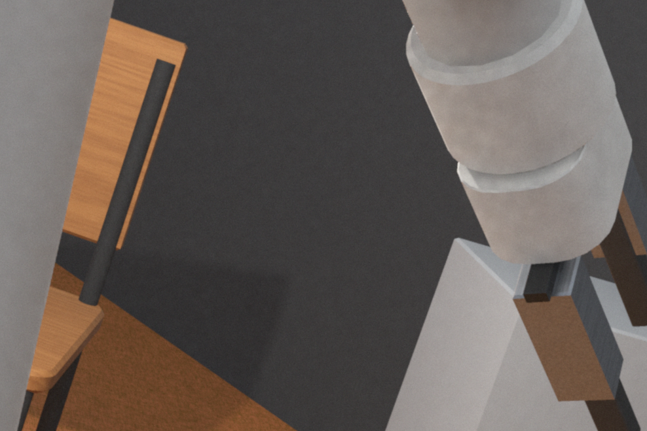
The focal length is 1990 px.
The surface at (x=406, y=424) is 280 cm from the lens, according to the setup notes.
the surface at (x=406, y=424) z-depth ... 280 cm
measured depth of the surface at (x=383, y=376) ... 404 cm
